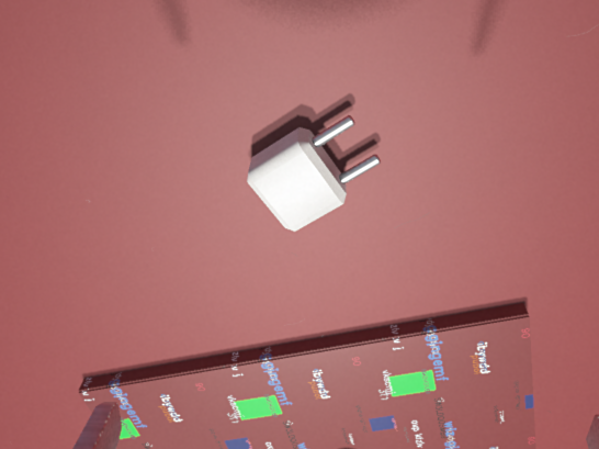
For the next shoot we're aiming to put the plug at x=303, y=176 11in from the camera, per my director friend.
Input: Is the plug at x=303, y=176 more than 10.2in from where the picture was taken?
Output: No
